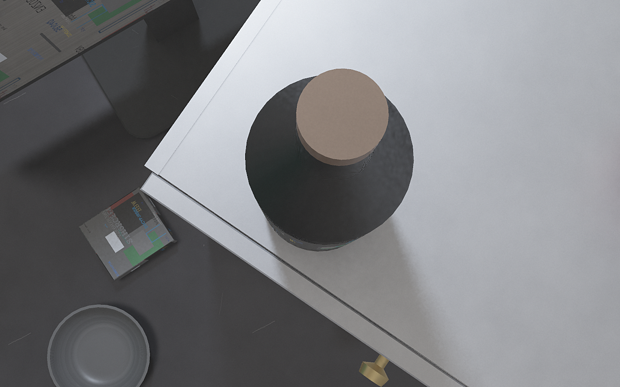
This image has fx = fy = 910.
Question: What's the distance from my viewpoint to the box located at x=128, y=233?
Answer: Around 1011 millimetres

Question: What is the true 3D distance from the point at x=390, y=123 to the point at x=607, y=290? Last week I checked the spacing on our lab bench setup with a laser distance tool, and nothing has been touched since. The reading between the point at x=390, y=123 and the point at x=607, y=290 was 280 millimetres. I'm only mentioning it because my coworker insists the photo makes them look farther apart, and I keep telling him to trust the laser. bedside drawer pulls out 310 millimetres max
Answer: 280 millimetres

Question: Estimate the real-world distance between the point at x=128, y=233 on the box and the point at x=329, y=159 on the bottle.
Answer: Around 755 millimetres

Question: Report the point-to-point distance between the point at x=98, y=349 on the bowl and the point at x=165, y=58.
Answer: Around 344 millimetres

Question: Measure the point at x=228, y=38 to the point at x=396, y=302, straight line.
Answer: Around 552 millimetres

